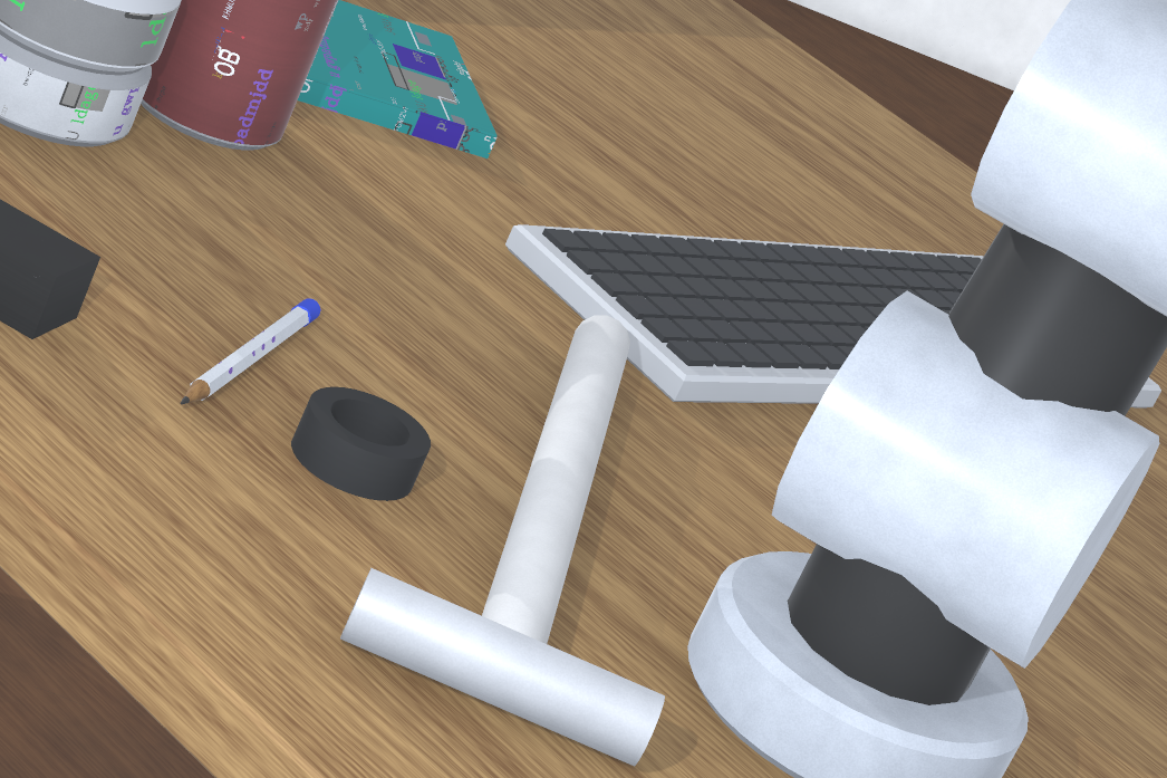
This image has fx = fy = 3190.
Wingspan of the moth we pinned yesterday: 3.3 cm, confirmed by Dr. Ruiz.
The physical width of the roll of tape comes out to 4.8 cm.
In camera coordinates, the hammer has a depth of 112.8 cm.
